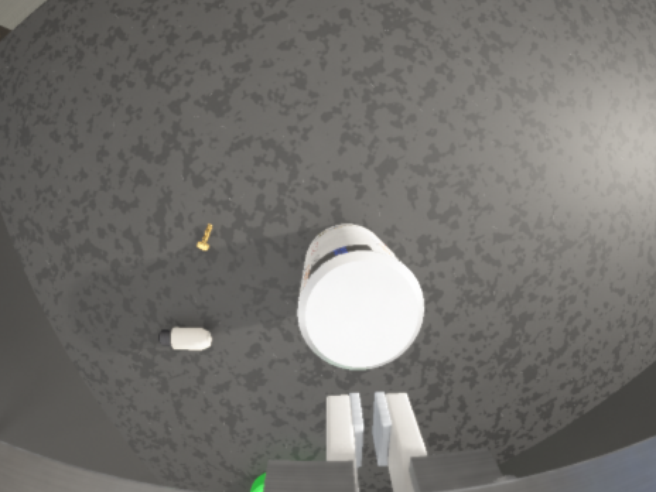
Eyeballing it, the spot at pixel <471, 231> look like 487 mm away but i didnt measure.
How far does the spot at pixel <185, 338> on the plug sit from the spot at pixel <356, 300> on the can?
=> Around 181 mm, point to point.
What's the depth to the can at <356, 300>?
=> Depth: 188 mm.
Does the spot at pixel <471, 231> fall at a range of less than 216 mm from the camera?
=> Nope.
